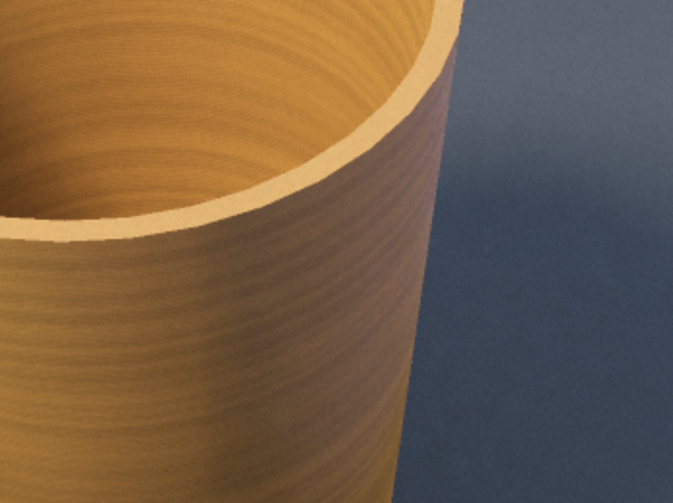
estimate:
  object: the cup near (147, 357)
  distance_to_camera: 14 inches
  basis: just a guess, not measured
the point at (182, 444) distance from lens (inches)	14.2
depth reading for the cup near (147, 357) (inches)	13.7
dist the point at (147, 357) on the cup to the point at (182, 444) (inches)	0.6
